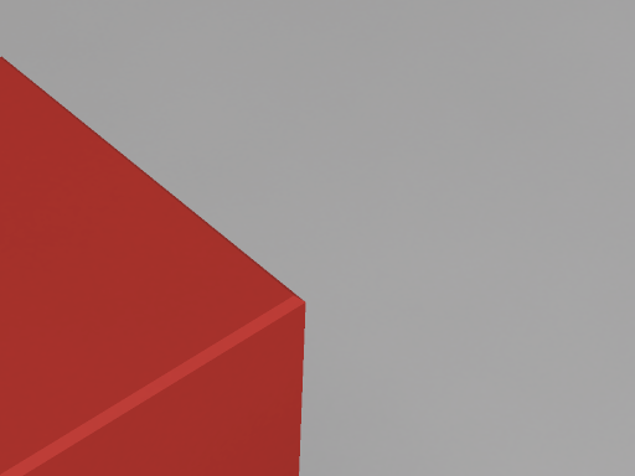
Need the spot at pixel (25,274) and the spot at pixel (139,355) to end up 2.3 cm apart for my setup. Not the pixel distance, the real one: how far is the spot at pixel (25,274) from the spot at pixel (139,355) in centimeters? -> 1.7
